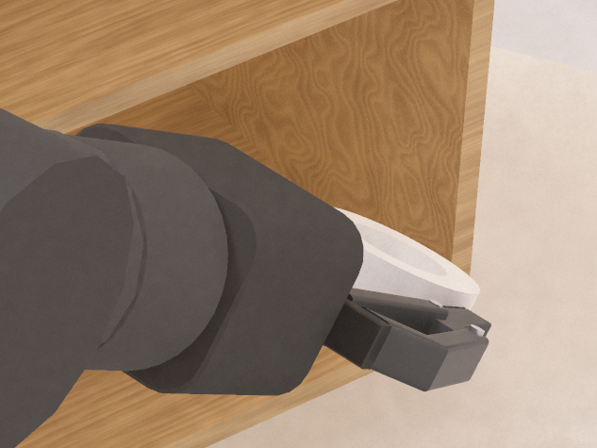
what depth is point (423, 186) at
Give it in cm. about 138.4 centimeters
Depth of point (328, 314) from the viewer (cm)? about 114.4 centimeters
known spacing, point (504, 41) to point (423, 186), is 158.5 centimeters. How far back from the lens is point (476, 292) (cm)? about 123.9 centimeters
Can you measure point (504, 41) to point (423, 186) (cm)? 158.5 centimeters
